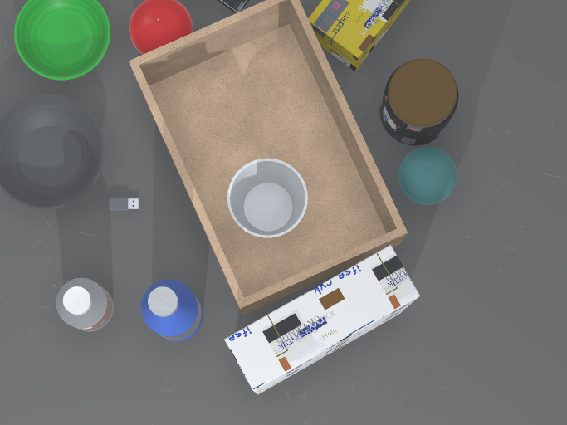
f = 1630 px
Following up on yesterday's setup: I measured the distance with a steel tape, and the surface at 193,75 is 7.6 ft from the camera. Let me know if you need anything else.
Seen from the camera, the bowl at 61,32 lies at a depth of 7.6 ft.
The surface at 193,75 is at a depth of 7.6 ft.
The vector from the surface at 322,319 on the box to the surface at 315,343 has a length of 0.1 ft.
